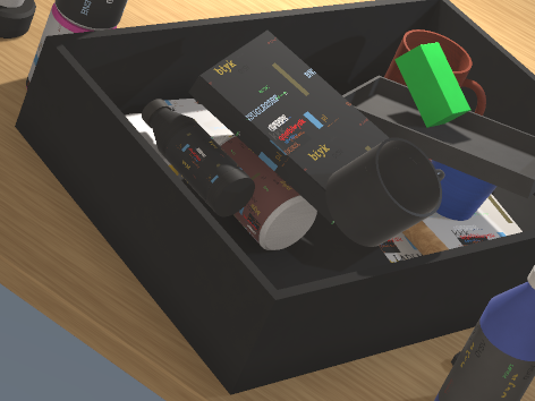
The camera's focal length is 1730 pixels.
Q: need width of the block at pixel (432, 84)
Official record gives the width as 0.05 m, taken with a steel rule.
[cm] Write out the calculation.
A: Physical size ≈ 5.0 cm (your figure)
So the width is 5.0 cm.
